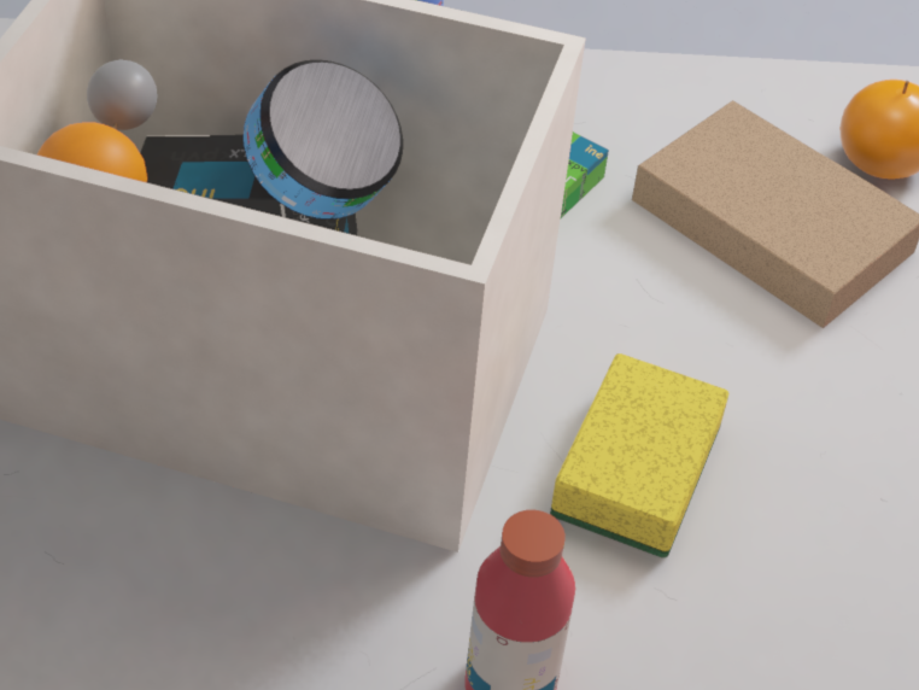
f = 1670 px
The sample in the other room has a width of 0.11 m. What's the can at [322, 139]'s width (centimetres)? 8.3 cm.
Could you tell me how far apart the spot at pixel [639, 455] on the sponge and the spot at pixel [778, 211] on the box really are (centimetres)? 23.4 cm.
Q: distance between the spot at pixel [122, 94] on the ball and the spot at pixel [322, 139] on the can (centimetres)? 12 cm.
